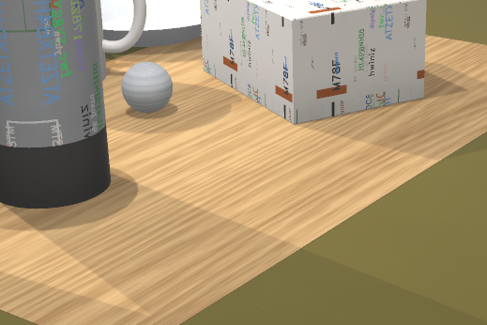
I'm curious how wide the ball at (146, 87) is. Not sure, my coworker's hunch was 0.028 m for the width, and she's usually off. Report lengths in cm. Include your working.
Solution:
Distance ≈ 85.5 cm
Opposite edges: (122, 87), (172, 87)
Size in pixels = 172 - 122 = 50 px
Focal length ≈ 1170 px
True size = distance · size in pixels / focal length = 85.5 · 50 / 1170 = 3.7 cm
